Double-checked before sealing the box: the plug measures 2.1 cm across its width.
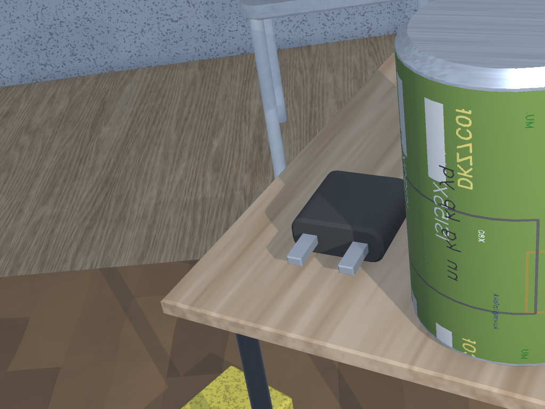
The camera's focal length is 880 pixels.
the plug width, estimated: 2.1 cm
